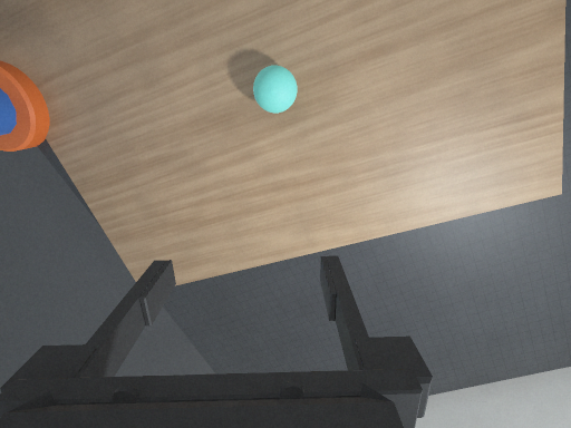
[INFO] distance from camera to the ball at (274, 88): 24.5 centimeters
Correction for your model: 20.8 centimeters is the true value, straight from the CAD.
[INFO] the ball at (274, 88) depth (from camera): 20.8 centimeters
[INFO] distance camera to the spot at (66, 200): 107.6 centimeters
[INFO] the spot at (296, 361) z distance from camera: 36.6 centimeters
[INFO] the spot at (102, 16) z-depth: 23 centimeters
